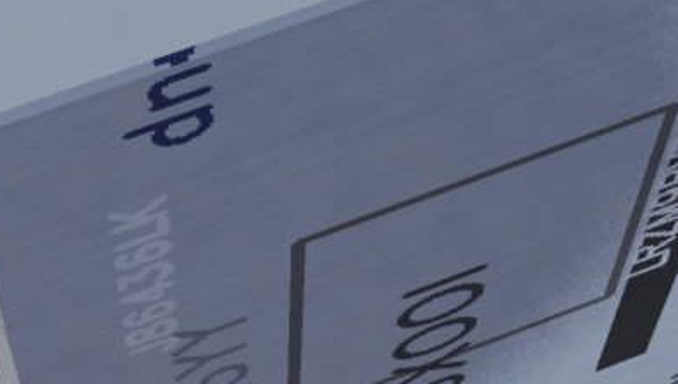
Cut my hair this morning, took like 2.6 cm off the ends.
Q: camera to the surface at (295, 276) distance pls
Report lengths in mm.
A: Along the camera's viewing axis, the surface at (295, 276) is 225 mm out.
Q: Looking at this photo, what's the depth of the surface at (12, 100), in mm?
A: The camera is separated from the surface at (12, 100) by 175 mm.
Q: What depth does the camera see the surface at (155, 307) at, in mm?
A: In camera coordinates, the surface at (155, 307) has a depth of 218 mm.
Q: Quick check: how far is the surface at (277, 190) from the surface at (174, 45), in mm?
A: From the surface at (277, 190) to the surface at (174, 45) it is 31 mm.
